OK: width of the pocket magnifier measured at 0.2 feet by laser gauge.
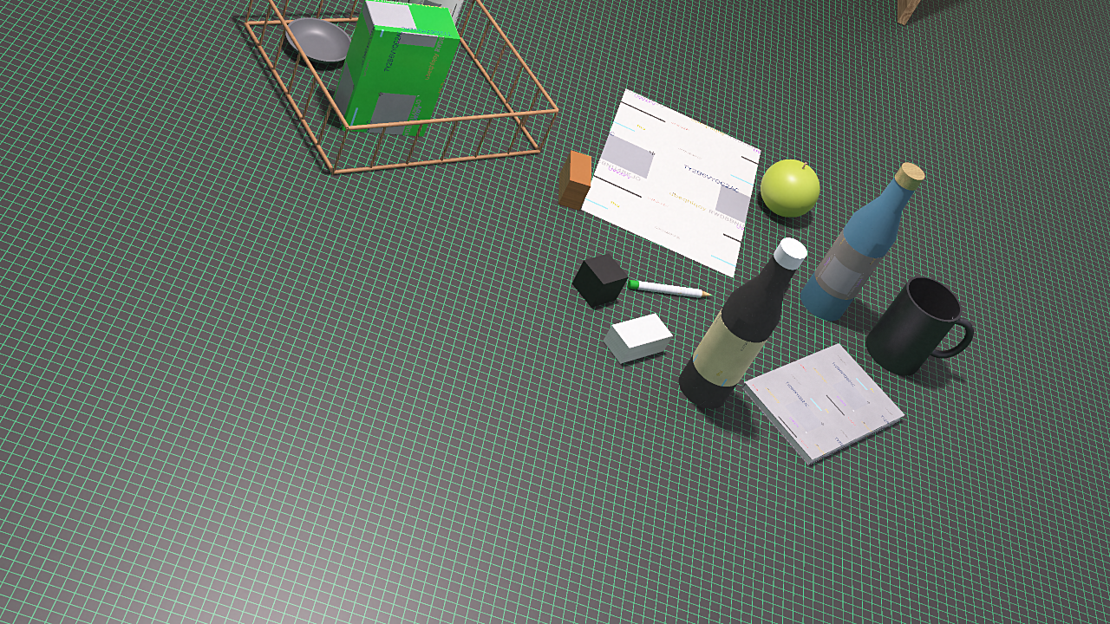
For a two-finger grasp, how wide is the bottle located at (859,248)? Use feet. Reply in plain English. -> Somewhere near 0.2 feet.
